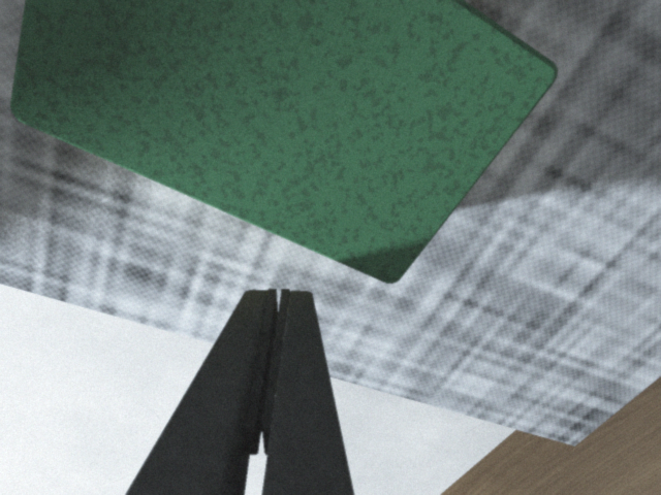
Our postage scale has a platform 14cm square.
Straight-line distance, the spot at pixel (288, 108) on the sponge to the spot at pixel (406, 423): 15cm.
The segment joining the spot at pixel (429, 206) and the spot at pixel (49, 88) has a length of 8cm.
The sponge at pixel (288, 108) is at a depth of 8cm.
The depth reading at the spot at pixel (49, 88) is 8cm.
